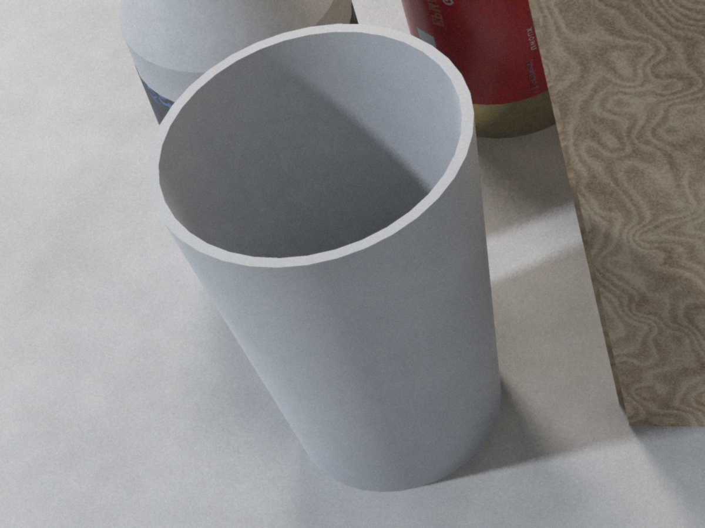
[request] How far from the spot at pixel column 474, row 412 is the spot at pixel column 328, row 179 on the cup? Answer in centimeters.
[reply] 7.5
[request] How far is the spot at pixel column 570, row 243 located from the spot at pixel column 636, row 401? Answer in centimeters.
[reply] 7.3
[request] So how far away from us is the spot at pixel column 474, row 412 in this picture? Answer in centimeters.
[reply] 62.9
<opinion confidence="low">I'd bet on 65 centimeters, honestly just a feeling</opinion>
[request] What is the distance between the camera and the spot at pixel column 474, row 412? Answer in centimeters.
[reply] 62.9
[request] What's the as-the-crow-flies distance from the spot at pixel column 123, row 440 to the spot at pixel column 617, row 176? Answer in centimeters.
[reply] 18.8
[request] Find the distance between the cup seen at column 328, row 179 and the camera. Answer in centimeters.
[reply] 63.7
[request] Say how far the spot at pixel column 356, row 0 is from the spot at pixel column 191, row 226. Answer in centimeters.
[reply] 20.1
